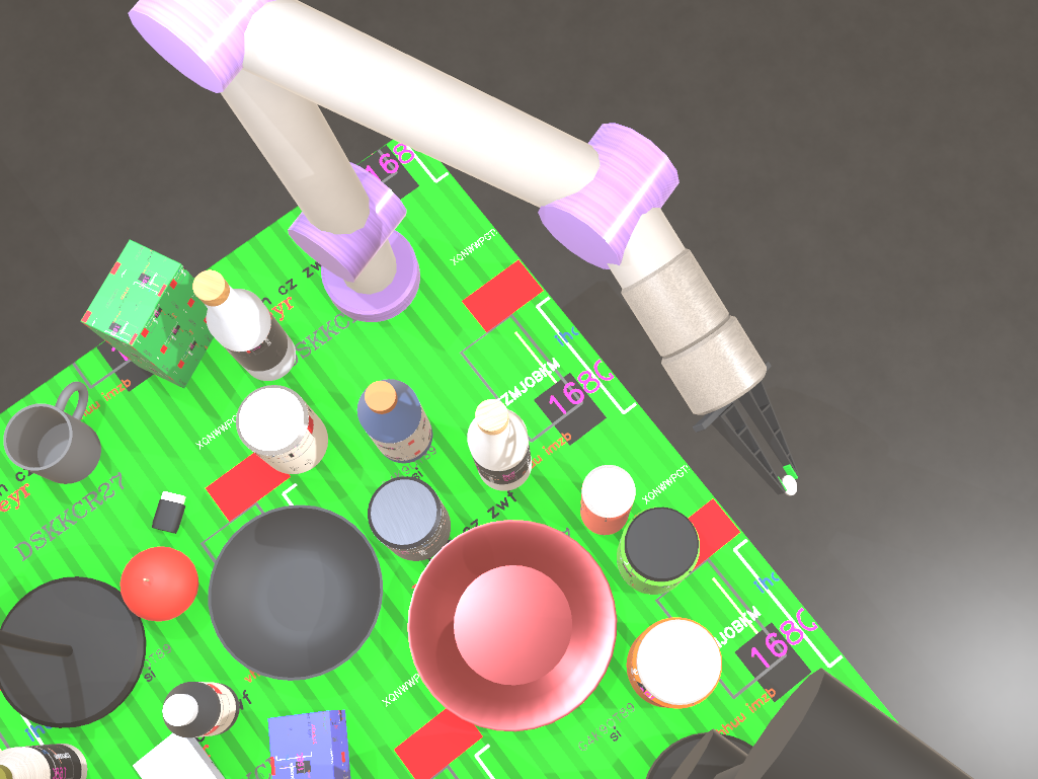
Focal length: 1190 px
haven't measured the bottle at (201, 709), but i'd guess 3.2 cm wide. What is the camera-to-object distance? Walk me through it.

True size ~ 5.3 cm
Opposite edges: (201, 682), (201, 736)
Apparent size = 736 - 682 = 54 px
Depth = focal length * true size / apparent size = 1190 * 5.3 / 54 = 116.8 cm
